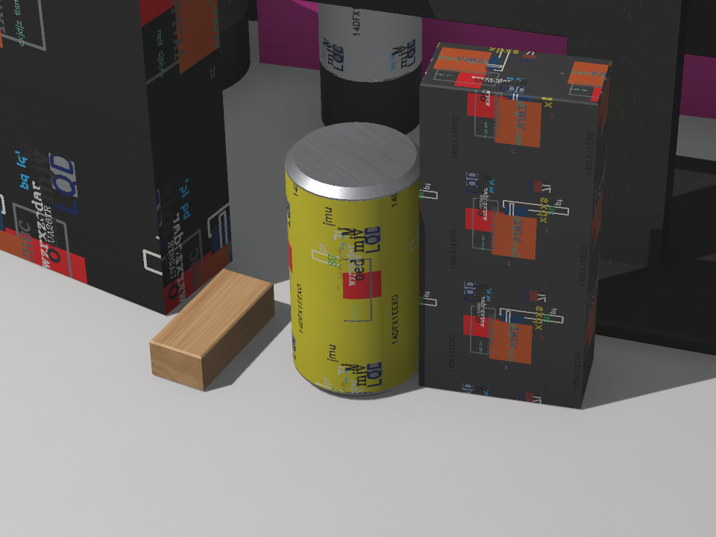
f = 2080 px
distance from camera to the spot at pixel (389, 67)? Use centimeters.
119.1 cm.
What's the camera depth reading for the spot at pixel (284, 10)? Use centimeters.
127 cm.
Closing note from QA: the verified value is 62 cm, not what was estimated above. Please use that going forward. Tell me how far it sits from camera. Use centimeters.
62 cm.
